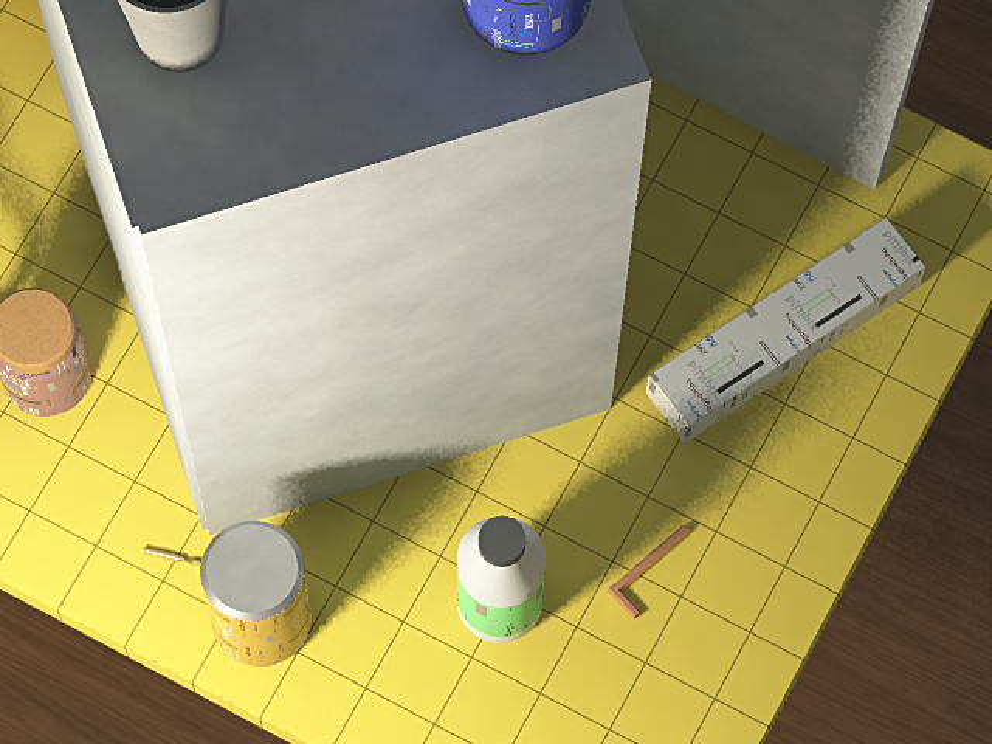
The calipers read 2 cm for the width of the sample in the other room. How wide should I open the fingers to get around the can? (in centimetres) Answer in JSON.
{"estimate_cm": 6}
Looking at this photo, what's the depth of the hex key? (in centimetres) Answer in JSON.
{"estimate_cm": 236}
